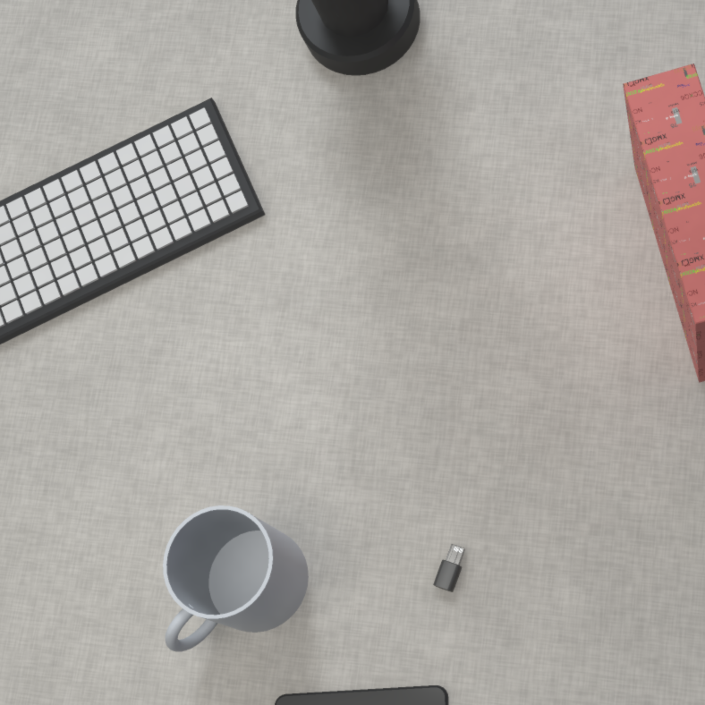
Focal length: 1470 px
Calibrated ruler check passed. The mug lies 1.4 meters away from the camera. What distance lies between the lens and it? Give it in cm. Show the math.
Distance from the camera = 140.0 cm (your figure)
Answer: 140.0 cm
